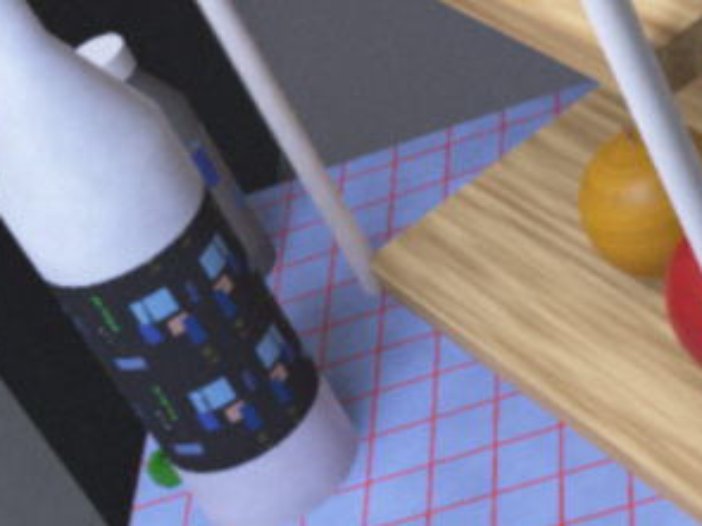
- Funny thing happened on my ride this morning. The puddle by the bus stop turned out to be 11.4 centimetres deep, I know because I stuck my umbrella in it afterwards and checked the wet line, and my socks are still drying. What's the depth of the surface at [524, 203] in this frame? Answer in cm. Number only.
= 107.3
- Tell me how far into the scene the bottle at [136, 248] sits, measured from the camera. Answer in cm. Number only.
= 90.9
